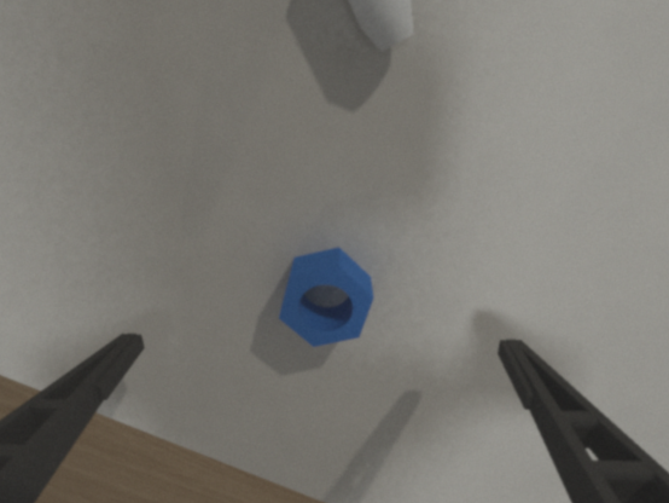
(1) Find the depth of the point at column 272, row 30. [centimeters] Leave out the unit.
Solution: 11
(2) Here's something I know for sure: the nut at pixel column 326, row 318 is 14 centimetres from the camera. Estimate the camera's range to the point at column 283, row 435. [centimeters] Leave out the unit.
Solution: 17
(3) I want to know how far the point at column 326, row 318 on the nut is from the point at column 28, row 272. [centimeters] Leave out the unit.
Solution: 10
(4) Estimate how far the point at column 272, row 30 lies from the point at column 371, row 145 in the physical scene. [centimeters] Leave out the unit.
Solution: 4
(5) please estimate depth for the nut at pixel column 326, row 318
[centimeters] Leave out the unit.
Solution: 14
